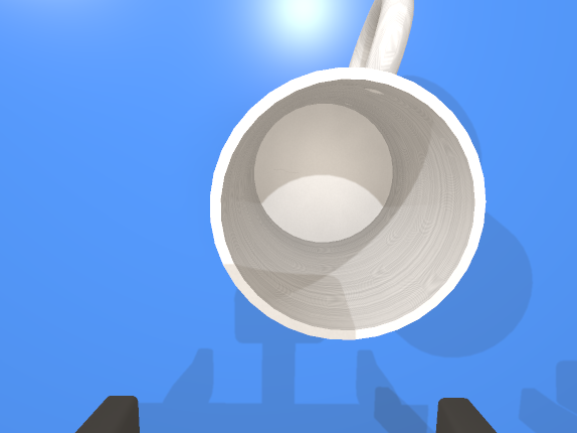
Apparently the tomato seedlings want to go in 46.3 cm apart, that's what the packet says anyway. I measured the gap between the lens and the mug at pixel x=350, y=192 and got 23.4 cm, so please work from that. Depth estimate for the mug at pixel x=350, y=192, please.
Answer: 23.4 cm
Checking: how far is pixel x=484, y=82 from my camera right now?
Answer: 22.7 cm
